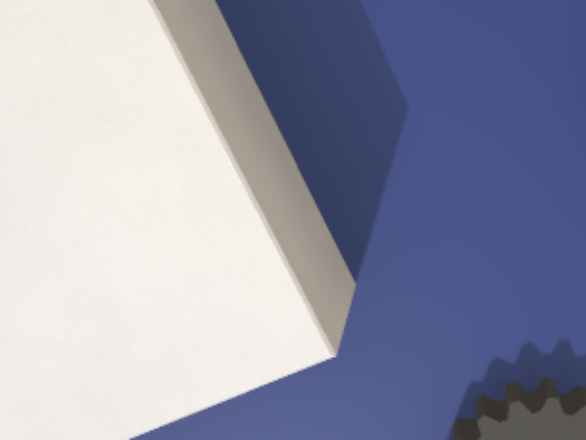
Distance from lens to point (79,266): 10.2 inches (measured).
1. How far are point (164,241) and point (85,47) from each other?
around 2.3 inches
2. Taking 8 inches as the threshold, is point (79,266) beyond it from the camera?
yes
